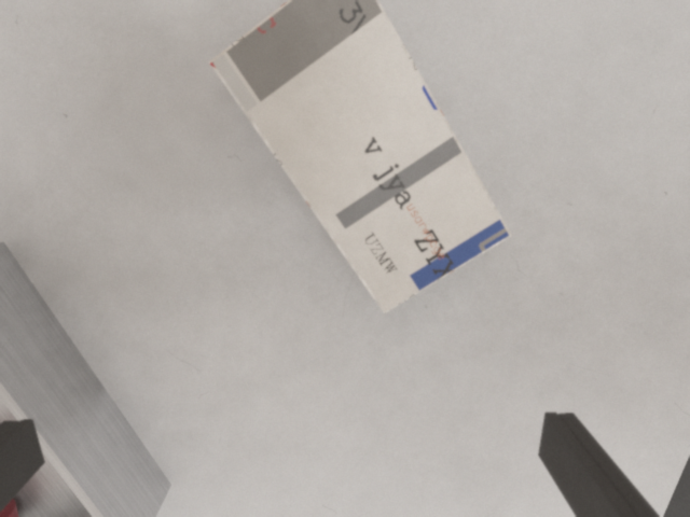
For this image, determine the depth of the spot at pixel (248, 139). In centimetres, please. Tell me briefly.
The depth is 12.6cm.

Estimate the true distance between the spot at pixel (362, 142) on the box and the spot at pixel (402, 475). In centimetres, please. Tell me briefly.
Somewhere around 13.2cm.

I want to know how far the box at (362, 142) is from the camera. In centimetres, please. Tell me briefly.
I'd estimate 10.5cm.

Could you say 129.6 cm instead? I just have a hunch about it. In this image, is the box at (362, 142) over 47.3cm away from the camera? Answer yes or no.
No

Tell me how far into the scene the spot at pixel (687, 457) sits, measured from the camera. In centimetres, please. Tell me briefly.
16.2cm or so.

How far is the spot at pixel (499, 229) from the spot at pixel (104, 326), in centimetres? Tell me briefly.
13.5cm or so.

